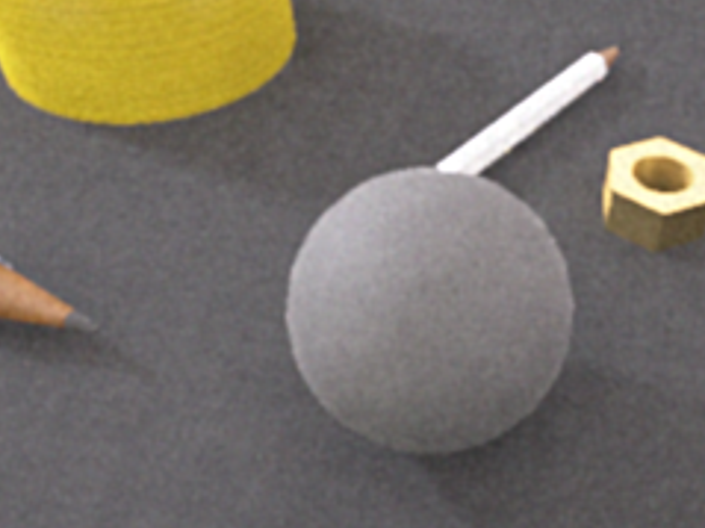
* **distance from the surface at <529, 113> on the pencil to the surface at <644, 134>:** 44 mm
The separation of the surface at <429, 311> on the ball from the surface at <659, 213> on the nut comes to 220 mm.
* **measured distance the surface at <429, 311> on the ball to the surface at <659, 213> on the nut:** 220 mm
